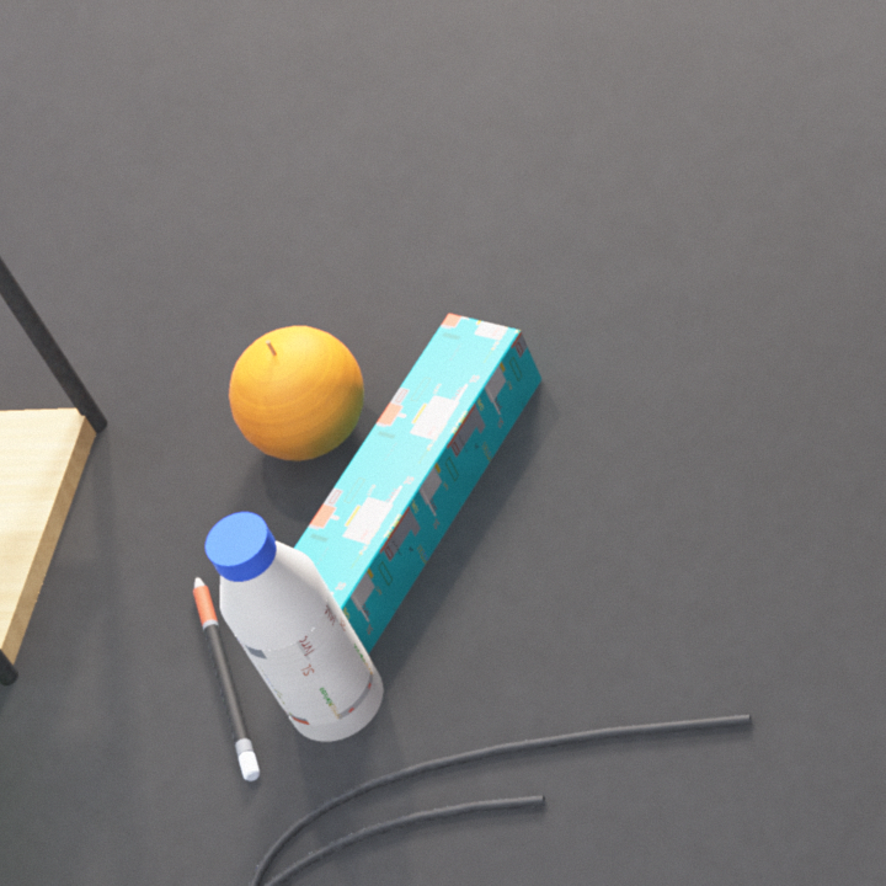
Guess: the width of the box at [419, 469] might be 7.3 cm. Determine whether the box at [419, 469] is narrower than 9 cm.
Yes
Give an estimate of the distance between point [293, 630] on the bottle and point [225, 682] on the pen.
Approximately 11.2 cm
